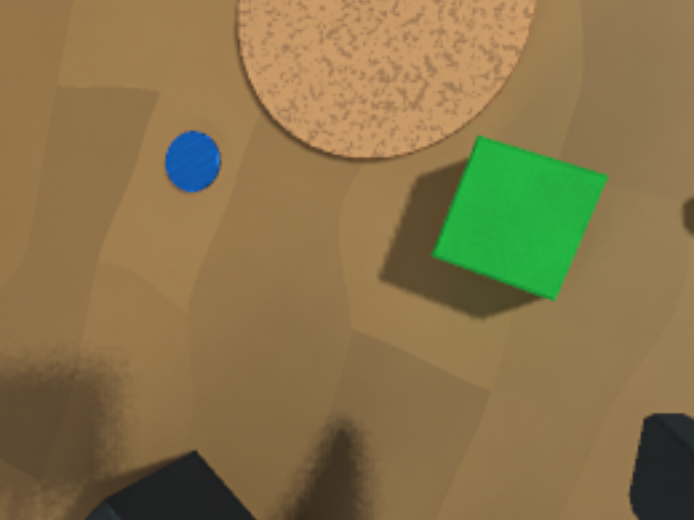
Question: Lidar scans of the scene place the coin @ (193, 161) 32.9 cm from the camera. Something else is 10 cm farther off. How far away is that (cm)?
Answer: Going by the figure you gave, it's 42.9 cm.

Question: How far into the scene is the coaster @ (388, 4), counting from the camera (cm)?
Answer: That's 30.3 cm.

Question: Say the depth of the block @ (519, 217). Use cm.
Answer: It's 25.6 cm away.

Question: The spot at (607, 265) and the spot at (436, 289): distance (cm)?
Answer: 6.1 cm

